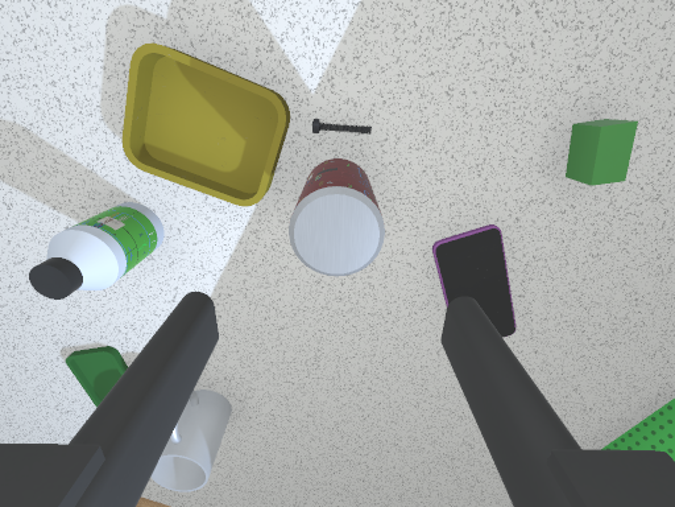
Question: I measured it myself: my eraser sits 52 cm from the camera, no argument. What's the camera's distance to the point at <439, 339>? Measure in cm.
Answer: 41.2

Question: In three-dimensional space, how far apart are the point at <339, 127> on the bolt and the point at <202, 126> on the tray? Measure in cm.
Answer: 12.7

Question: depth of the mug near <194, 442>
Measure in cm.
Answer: 38.5

